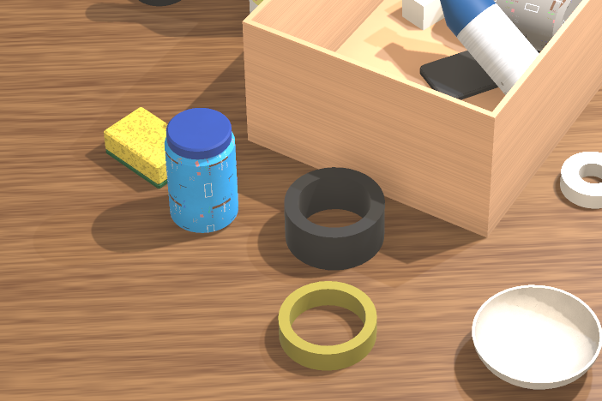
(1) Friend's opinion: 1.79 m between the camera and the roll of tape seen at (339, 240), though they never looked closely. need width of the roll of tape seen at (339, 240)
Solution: 0.1 m
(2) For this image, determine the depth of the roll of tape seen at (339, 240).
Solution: 1.99 m
